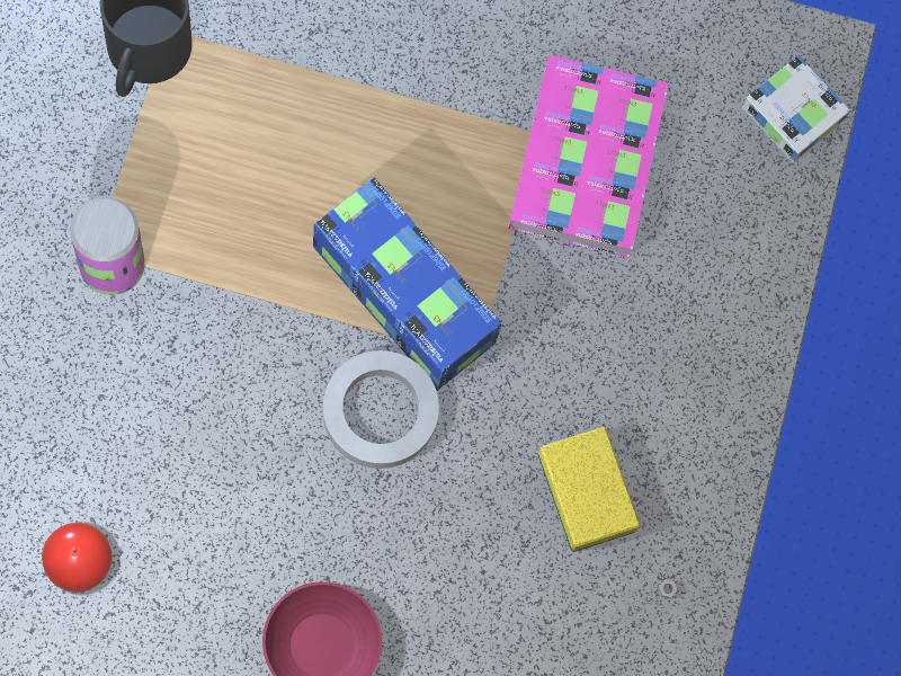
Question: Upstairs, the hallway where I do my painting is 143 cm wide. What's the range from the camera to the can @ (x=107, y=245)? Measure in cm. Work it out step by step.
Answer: Actual span ≈ 6.3 cm
Edge pixels: (75, 252), (140, 239)
Span in the image = √((140 − 75)² + (252 − 239)²) = 66 px
Focal length ≈ 2470 px
Distance from the camera = focal length × actual span ÷ span in the image = 2470 × 6.3 ÷ 66 = 235.8 cm
